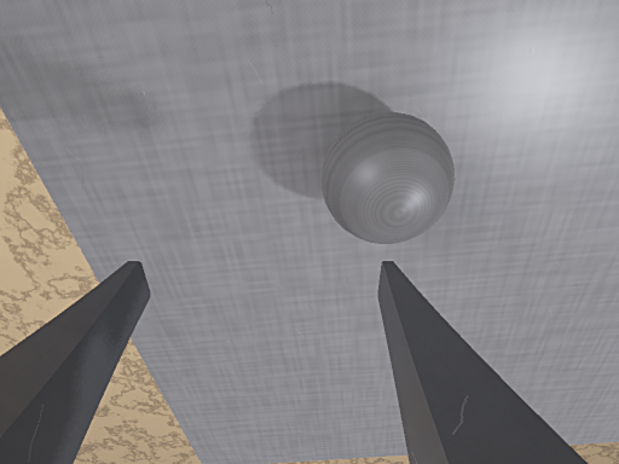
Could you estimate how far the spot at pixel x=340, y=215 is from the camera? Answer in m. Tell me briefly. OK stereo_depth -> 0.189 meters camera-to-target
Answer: Using the given value, 0.189 meters.
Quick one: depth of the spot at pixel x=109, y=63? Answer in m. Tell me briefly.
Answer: The camera is 0.199 meters from the spot at pixel x=109, y=63.
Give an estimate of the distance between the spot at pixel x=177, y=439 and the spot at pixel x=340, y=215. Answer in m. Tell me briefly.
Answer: Straight line: 2.512 meters.
